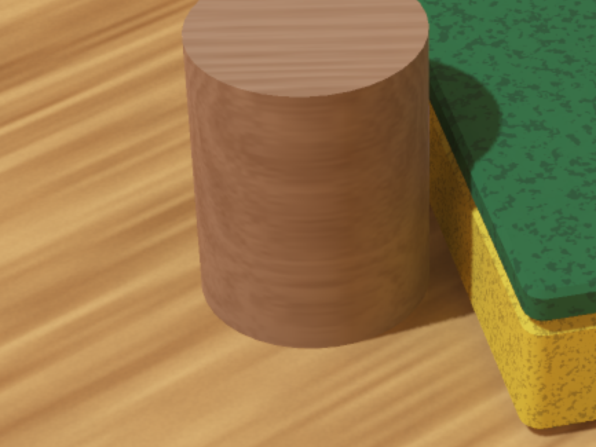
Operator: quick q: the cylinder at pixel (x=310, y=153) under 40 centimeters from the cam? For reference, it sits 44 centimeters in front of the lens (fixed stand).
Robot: No.
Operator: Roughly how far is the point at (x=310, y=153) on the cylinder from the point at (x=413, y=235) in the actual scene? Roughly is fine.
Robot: 4 centimeters.
